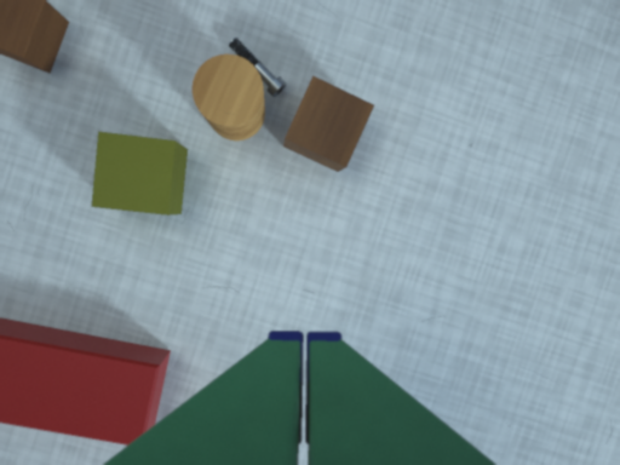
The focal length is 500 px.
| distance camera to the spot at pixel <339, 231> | 247 millimeters |
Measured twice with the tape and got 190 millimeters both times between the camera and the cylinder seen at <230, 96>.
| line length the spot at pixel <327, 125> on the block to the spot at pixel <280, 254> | 67 millimeters |
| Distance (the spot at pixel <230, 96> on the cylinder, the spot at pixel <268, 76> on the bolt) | 42 millimeters |
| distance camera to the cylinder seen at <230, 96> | 190 millimeters |
